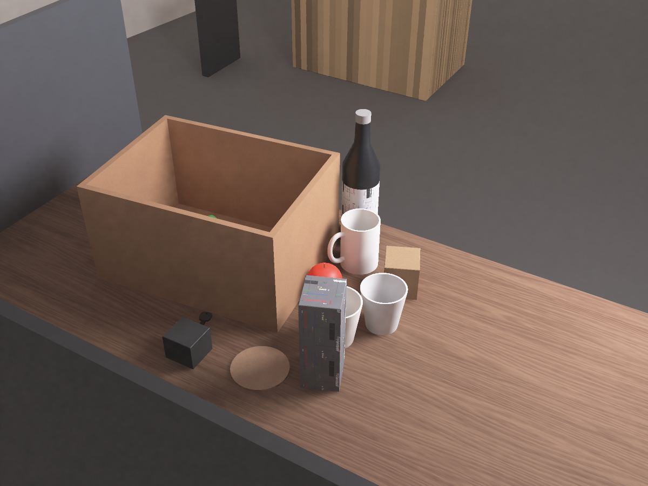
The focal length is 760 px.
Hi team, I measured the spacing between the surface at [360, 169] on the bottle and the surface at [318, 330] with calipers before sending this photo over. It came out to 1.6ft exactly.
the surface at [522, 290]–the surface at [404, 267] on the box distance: 1ft.
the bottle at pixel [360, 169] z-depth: 5.9ft.
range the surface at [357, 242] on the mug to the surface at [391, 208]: 6.4ft.
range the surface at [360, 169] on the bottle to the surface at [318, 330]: 1.6ft.
